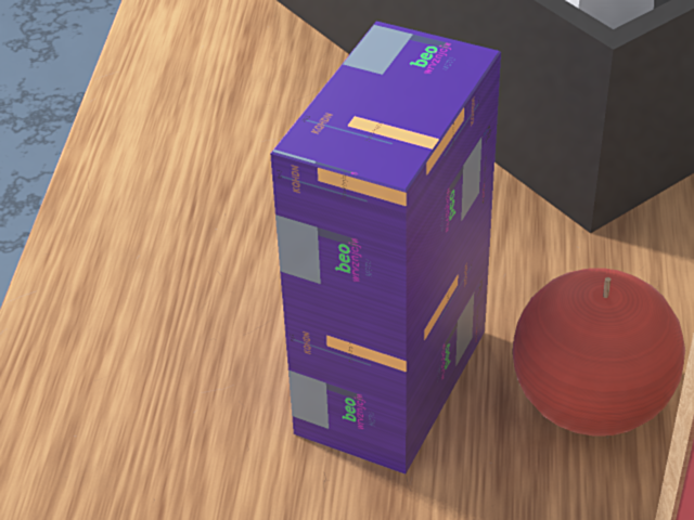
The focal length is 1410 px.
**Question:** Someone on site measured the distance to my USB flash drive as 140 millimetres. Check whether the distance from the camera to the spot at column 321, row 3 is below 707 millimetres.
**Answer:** no

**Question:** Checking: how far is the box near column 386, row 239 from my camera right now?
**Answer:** 550 millimetres

